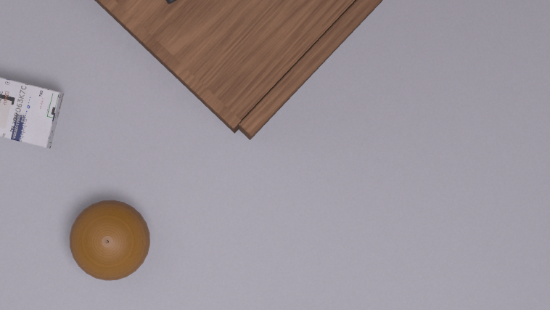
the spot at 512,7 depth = 5.9 ft
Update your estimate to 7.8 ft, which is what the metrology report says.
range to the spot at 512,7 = 7.8 ft
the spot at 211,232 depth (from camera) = 7.8 ft
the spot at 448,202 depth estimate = 7.8 ft
